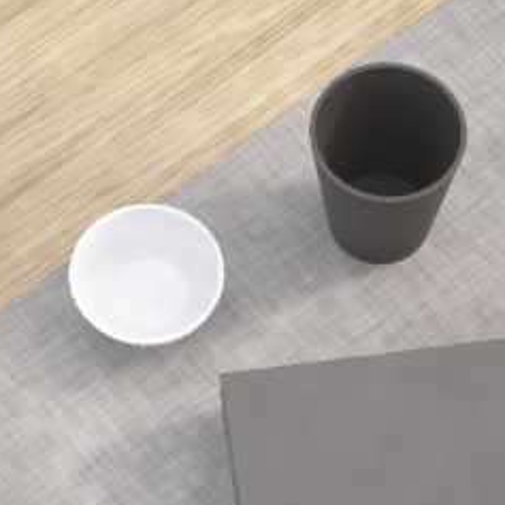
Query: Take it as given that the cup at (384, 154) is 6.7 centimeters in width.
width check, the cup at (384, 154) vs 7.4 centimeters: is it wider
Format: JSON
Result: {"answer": false}
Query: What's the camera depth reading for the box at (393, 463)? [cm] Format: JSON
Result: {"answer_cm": 97.1}
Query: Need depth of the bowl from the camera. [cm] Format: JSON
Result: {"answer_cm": 103.5}
